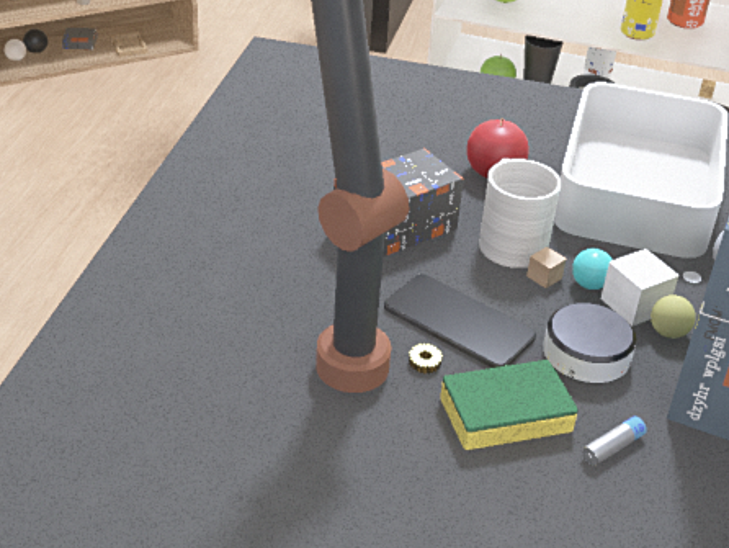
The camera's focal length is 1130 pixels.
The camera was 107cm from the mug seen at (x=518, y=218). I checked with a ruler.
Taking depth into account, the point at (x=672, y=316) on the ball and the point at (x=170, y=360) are 44.3cm apart.
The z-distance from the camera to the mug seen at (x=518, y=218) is 107cm.
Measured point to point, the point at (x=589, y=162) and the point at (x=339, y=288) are 45.8cm apart.
